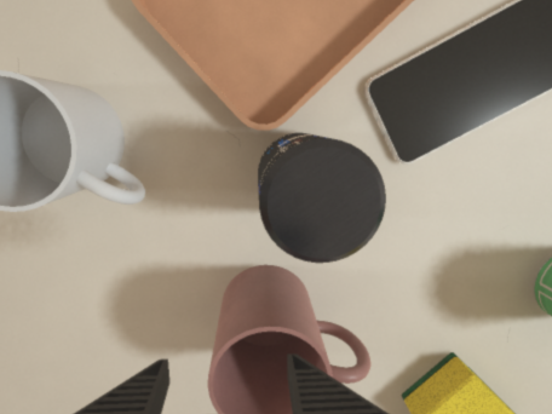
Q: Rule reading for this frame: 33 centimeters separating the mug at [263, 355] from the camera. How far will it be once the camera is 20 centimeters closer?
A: 13 centimeters
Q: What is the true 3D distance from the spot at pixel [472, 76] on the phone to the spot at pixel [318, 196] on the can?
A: 19.3 centimeters
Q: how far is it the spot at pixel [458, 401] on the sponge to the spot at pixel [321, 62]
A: 30.2 centimeters
